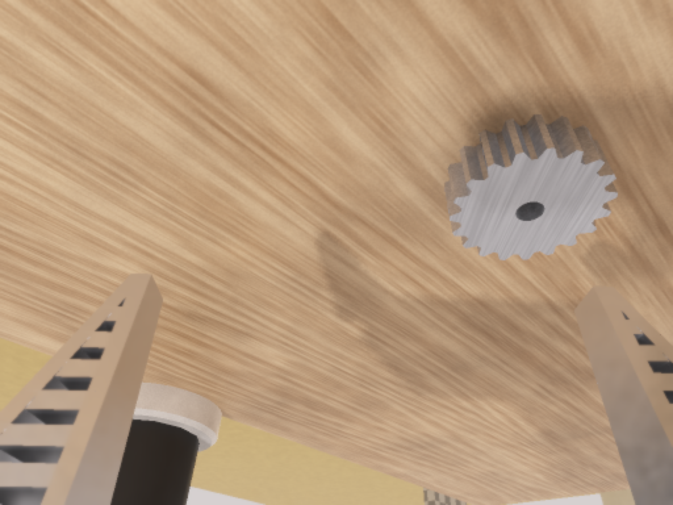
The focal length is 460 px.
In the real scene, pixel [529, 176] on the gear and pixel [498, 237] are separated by 27 millimeters, point to point.
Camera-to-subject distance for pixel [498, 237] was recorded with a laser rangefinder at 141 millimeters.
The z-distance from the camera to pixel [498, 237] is 141 millimeters.
